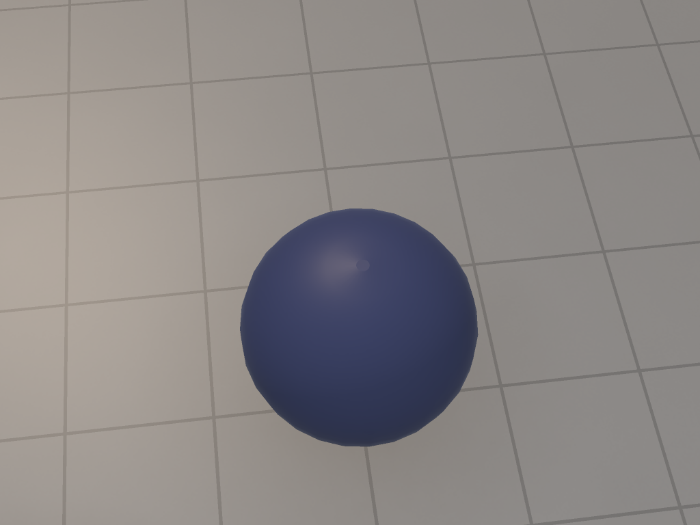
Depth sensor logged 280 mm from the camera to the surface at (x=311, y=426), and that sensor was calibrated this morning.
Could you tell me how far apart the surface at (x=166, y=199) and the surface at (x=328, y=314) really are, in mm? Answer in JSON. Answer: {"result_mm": 114}
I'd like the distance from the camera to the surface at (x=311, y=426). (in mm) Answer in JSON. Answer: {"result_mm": 280}
